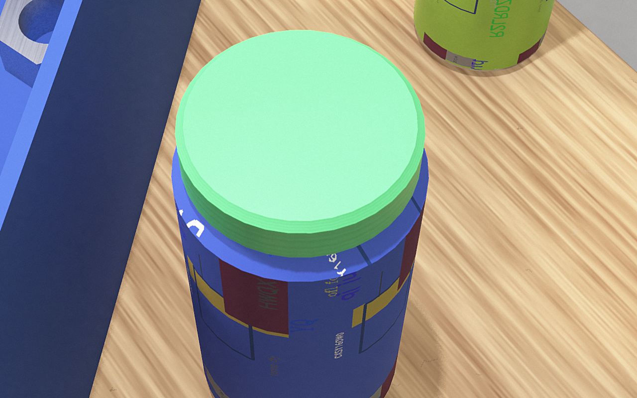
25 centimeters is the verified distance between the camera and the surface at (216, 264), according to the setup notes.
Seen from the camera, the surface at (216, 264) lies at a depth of 25 centimeters.
